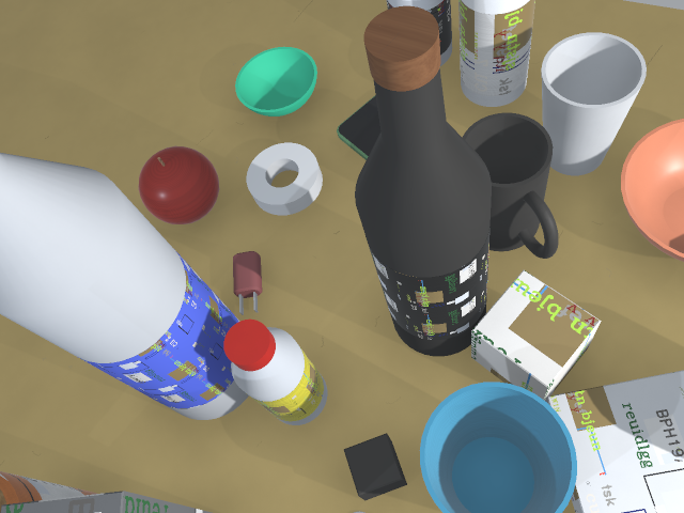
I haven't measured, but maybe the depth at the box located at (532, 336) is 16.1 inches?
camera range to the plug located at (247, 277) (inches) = 21.3
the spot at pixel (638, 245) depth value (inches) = 20
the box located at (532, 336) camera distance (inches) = 16.9
